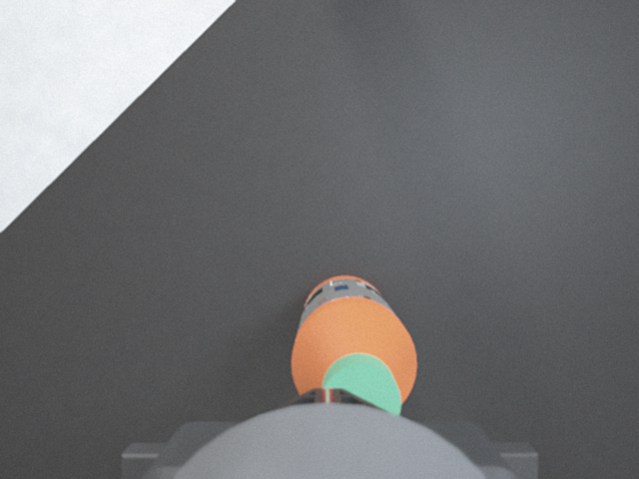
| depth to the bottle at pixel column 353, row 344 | 7.2 inches. |
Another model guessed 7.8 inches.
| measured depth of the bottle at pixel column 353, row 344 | 7.2 inches. |
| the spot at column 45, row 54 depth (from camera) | 37 inches. |
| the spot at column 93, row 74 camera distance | 37 inches. |
